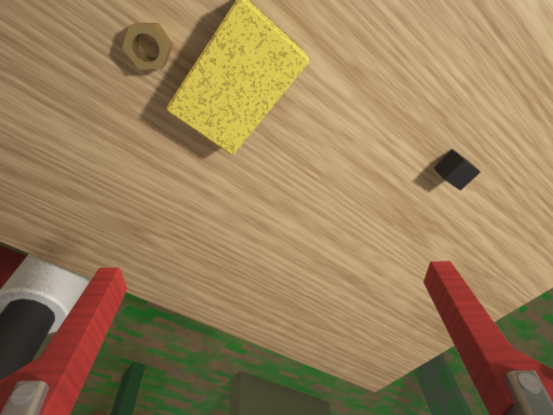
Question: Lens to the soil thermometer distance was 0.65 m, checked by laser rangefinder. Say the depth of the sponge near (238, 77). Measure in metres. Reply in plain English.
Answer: About 0.268 m.

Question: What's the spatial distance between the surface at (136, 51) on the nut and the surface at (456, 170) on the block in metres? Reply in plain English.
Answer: That's roughly 0.314 m.

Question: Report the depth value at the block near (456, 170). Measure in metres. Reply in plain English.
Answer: It's roughly 0.338 m from the lens.

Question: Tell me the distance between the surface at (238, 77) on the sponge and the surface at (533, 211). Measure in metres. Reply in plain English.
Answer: 0.383 m

